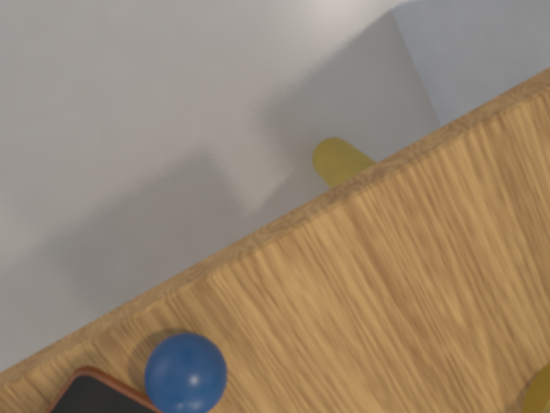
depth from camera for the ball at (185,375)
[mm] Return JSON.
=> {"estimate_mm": 239}
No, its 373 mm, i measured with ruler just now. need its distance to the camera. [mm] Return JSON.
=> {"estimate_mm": 373}
